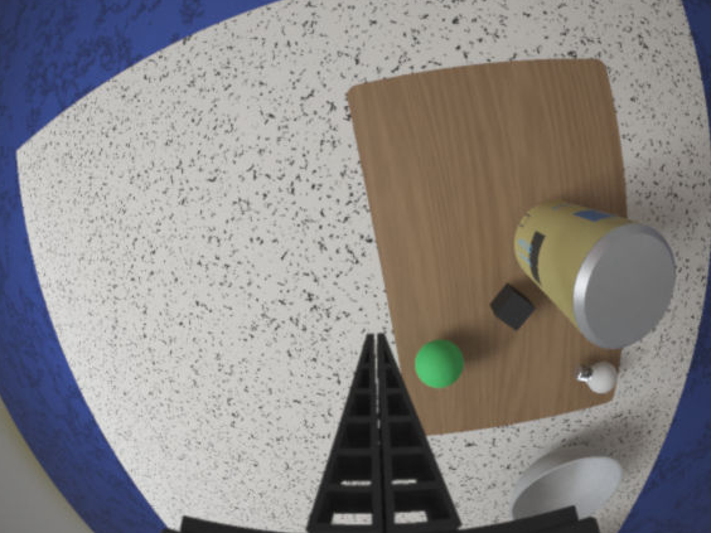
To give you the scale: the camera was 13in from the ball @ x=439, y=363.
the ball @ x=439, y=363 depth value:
13in.
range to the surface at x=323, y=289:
15.1in.
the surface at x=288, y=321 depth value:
15.9in.
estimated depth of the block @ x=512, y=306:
12.6in.
